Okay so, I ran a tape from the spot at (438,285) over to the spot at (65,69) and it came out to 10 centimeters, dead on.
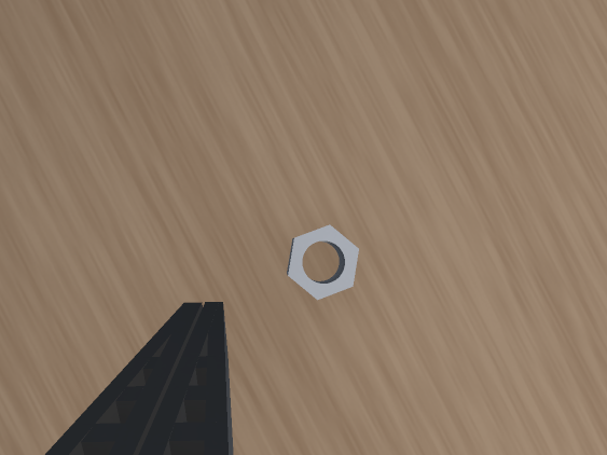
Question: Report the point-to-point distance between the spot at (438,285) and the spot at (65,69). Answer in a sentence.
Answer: It comes to 10 centimeters.

